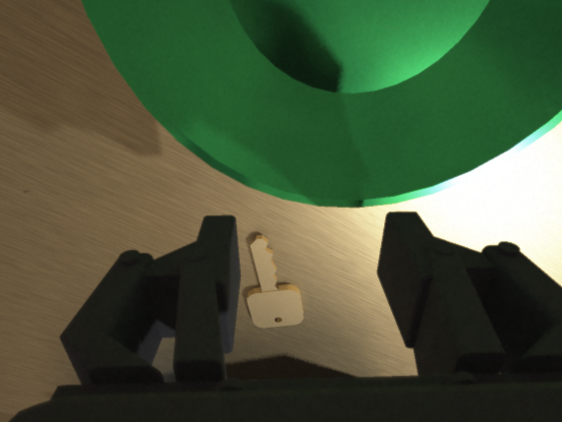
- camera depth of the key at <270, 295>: 17.3 centimeters.
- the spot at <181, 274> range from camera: 7.6 centimeters.
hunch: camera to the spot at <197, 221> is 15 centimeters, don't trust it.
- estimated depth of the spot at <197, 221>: 15.3 centimeters.
